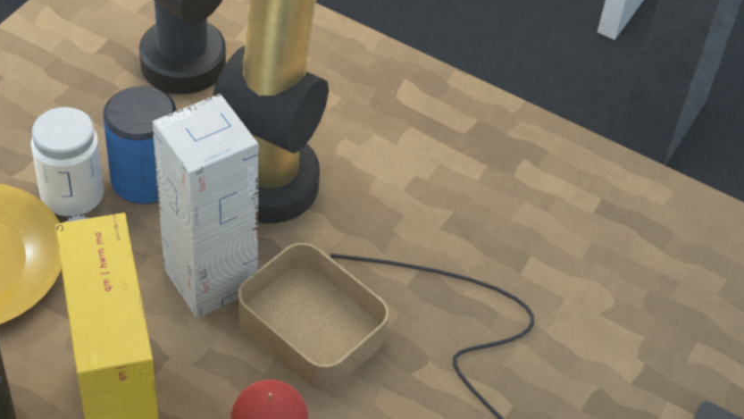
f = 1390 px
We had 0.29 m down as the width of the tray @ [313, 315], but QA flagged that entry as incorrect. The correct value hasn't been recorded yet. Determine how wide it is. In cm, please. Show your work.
Depth ≈ 135.3 cm
Edges: (260, 268), (365, 359)
Span in pixels = sqrt((365 - 260)^2 + (359 - 268)^2) = 139 px
Actual span = depth * span in pixels / focal length = 135.3 * 139 / 1390 = 13.5 cm
